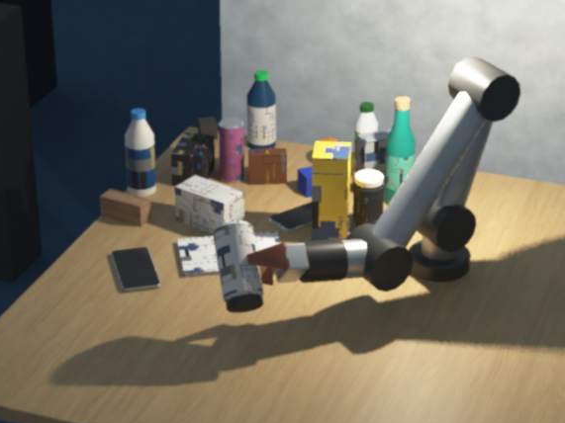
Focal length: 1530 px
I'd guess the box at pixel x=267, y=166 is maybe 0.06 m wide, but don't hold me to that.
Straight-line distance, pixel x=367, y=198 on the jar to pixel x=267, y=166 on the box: 0.3 m.
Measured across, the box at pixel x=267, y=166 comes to 0.08 m.
